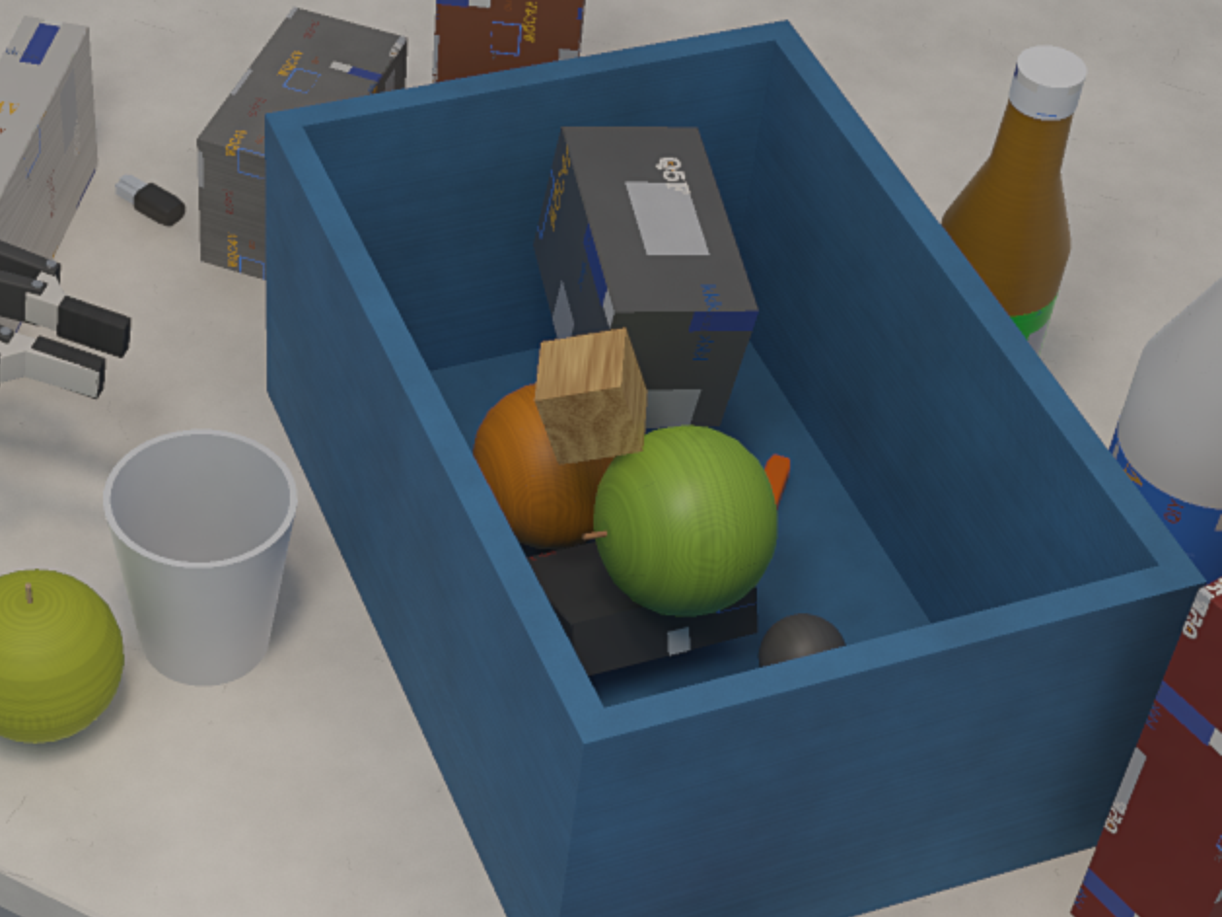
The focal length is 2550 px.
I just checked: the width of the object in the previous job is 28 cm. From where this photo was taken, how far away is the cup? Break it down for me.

Actual size ≈ 7.6 cm
Endpoints: (122, 578), (291, 532)
Apparent size = √((291 - 122)² + (578 - 532)²) = 175 px
Depth = focal length · actual size / apparent size = 2550 · 7.6 / 175 = 110.7 cm
